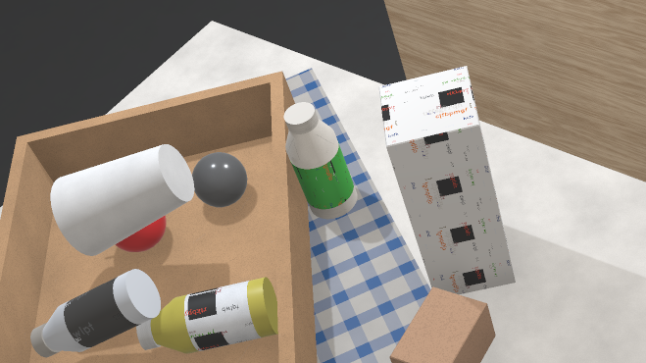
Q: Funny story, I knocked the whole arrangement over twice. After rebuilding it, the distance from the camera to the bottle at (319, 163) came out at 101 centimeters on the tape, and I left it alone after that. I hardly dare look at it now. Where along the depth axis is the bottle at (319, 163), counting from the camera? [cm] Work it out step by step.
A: Distance from the camera = 101.0 cm (your figure)
So the depth is 101.0 cm.
